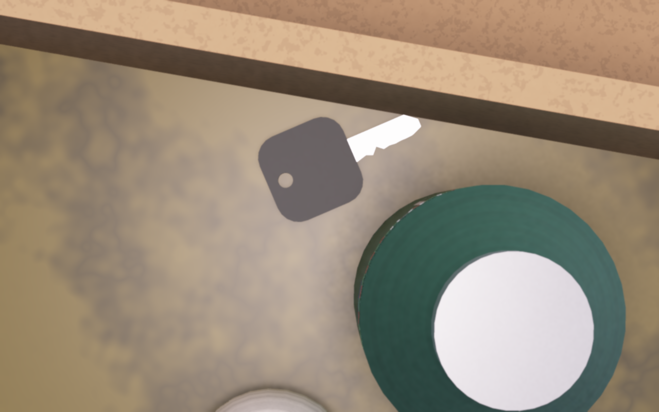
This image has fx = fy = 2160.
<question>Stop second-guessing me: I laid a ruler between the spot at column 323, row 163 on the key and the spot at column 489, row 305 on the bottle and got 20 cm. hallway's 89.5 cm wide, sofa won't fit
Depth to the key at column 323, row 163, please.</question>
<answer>65.5 cm.</answer>
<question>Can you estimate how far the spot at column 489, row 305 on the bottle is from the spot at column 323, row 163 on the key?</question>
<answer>It comes to 20 cm.</answer>
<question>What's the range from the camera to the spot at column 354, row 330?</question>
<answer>The camera is 65.8 cm from the spot at column 354, row 330.</answer>
